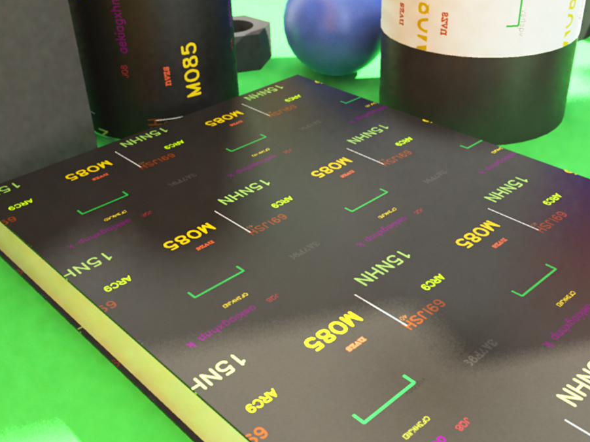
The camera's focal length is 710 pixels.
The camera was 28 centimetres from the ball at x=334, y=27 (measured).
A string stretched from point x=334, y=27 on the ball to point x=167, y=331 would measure 17 centimetres.
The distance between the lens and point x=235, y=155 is 21 centimetres.
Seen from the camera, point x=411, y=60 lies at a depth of 24 centimetres.
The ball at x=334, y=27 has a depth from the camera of 28 centimetres.
